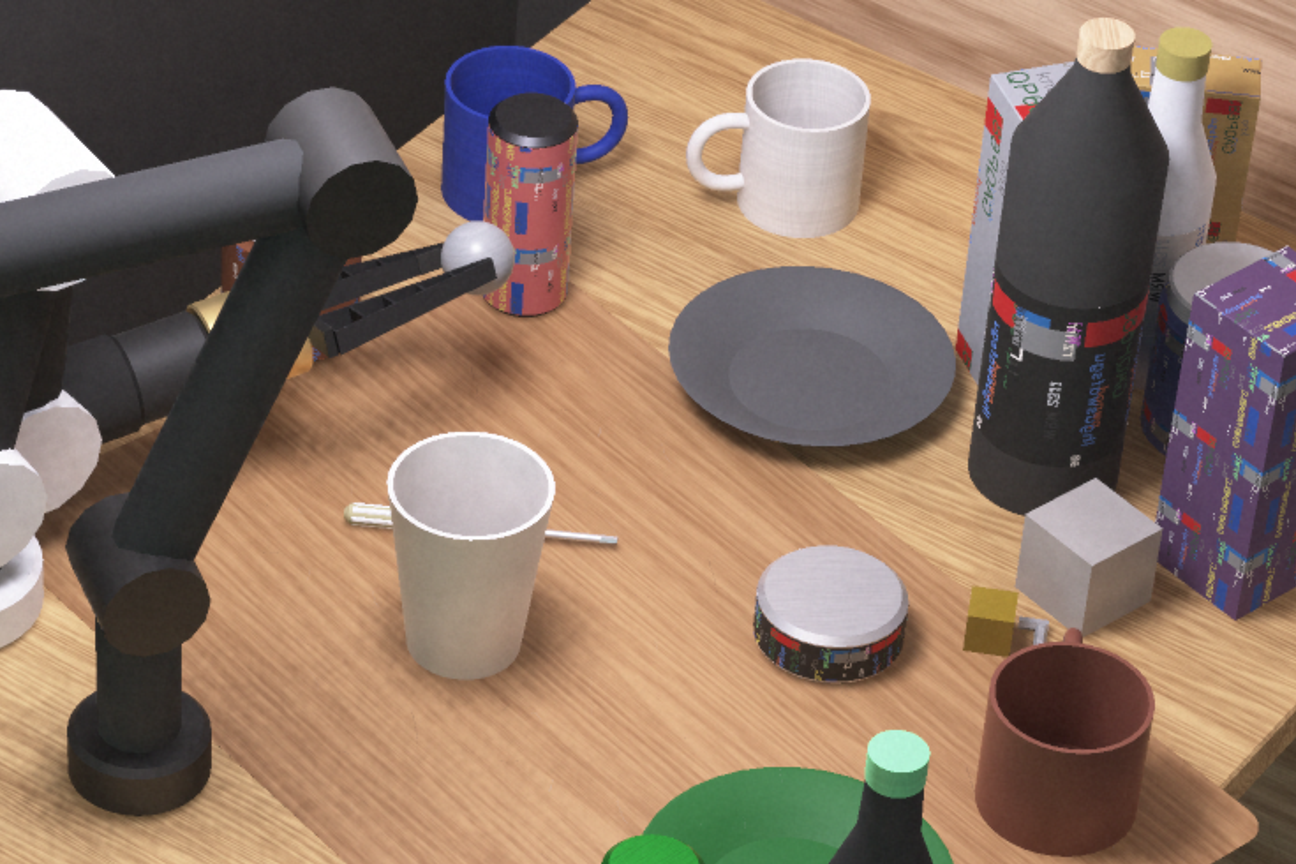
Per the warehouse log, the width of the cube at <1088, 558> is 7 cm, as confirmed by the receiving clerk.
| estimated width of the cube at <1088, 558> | 7 cm. |
